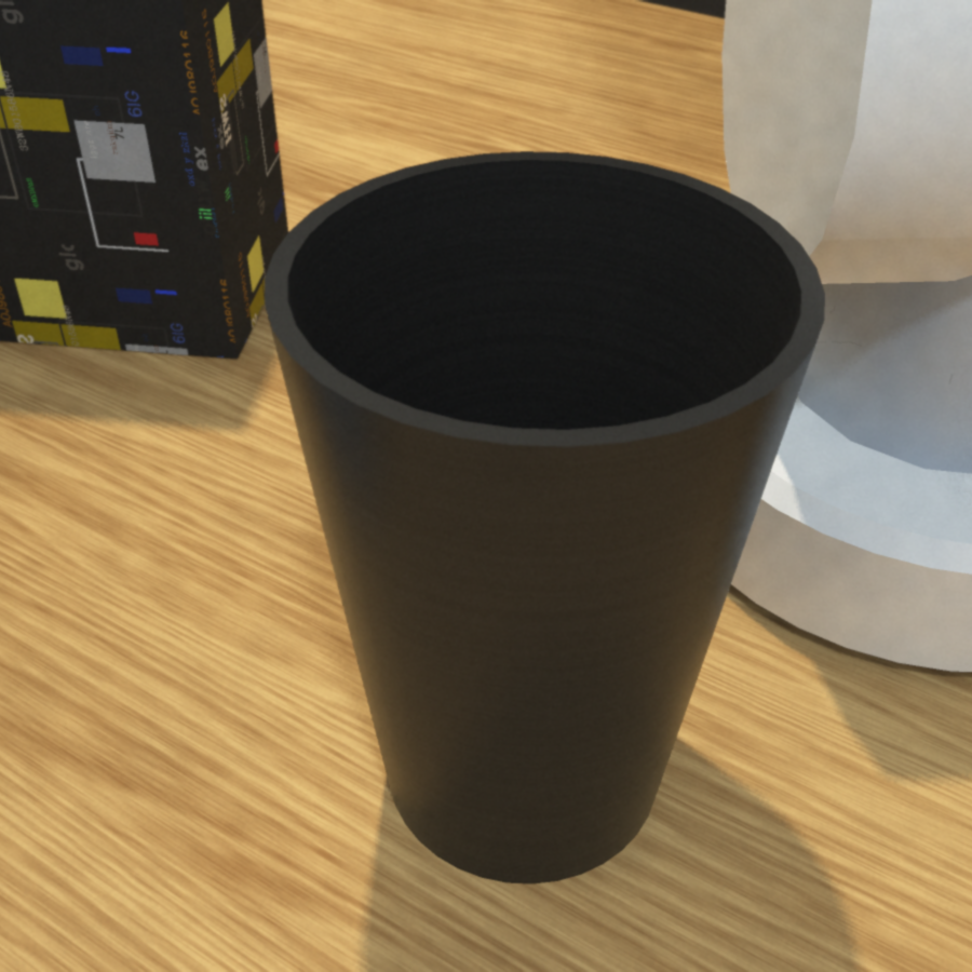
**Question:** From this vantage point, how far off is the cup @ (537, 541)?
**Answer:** 144 millimeters

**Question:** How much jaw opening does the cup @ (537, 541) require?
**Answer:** 64 millimeters

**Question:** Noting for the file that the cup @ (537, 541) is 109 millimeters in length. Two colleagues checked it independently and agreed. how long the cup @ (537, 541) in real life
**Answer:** 109 millimeters

